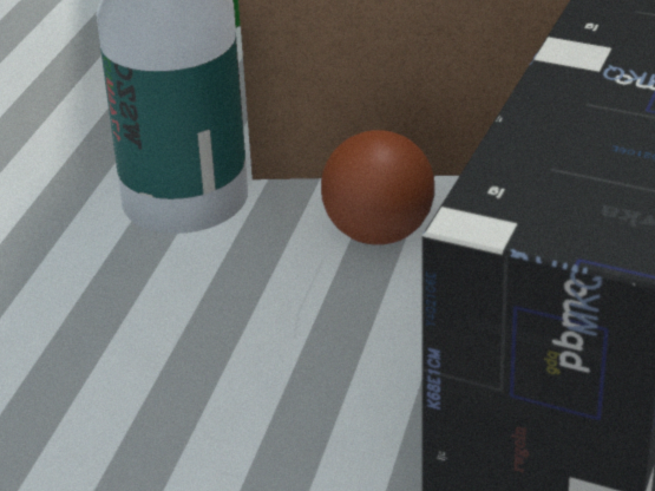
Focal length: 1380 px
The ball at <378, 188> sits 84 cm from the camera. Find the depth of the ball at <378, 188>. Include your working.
Depth ≈ 84.0 cm (given)
No estimate is needed, so the answer is 84.0 cm.
